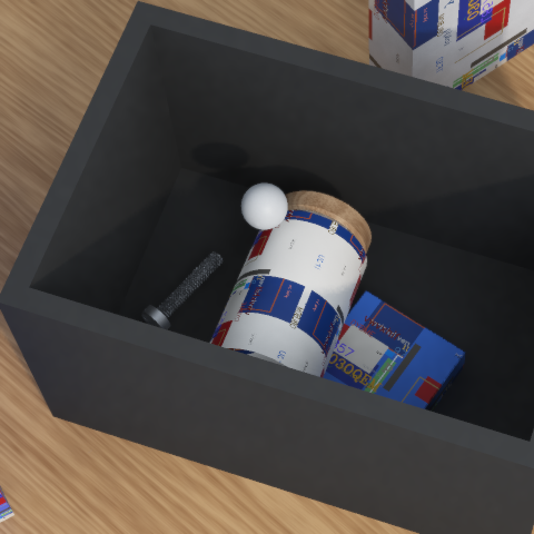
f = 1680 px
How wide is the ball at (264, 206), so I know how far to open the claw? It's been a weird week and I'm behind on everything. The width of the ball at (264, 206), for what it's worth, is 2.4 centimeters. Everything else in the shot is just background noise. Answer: 2.4 centimeters
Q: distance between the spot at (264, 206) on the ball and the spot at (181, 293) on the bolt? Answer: 9 centimeters
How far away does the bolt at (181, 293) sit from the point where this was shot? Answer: 93.7 centimeters
